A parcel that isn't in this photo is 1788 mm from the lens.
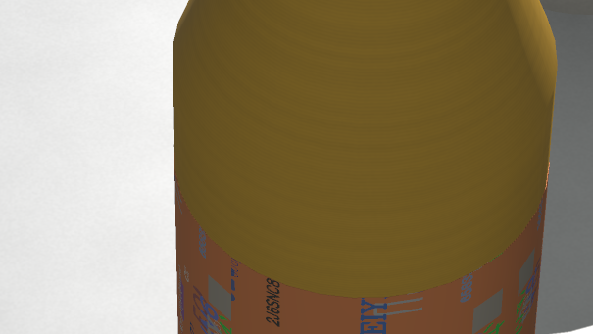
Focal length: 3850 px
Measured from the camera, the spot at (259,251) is 595 mm away.
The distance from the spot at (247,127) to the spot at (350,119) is 17 mm.
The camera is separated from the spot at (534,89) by 587 mm.
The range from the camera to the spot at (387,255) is 588 mm.
